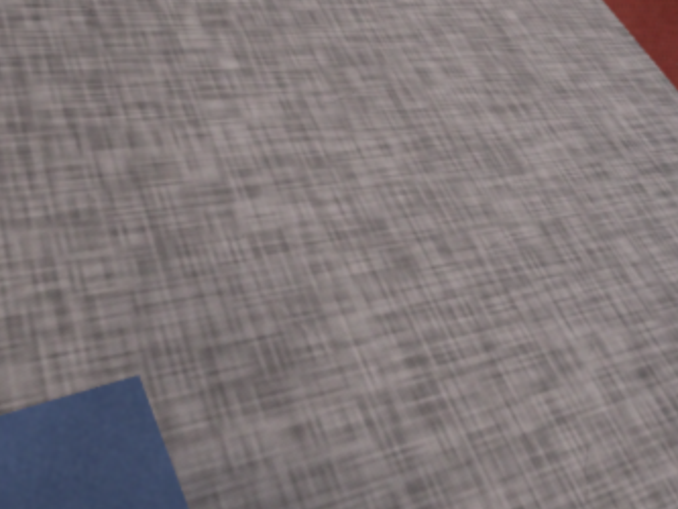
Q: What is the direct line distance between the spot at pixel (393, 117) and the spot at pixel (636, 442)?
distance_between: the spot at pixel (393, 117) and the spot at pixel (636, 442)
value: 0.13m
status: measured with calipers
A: 0.13m
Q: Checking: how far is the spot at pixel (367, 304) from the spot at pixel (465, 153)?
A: 0.075m
